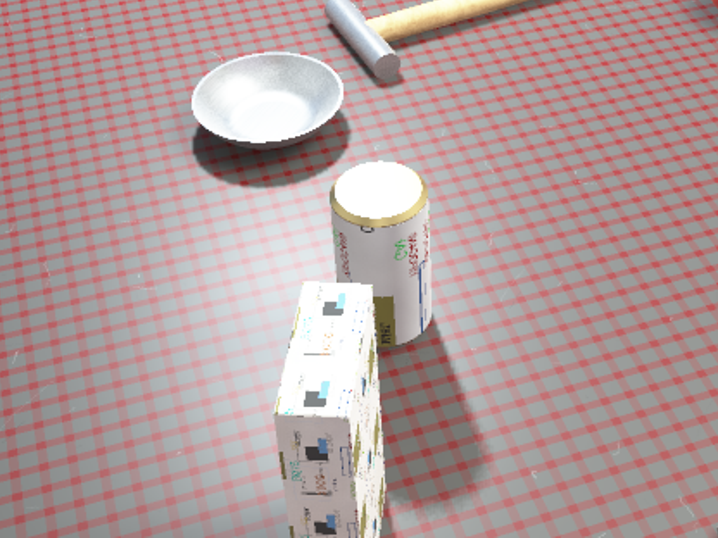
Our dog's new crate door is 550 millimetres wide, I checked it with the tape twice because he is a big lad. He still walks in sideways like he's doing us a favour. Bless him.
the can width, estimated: 63 millimetres.
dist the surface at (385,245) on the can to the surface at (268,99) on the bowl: 331 millimetres.
